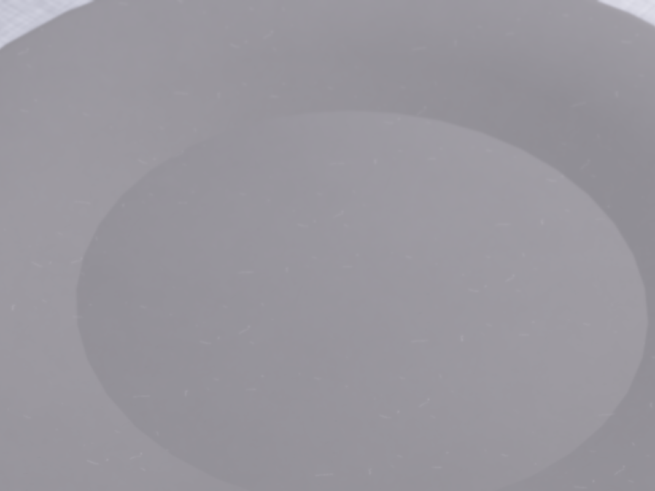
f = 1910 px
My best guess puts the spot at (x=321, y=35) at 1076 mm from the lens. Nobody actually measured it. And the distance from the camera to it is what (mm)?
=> 587
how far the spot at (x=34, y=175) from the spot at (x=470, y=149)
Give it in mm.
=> 127
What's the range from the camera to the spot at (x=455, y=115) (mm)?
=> 572
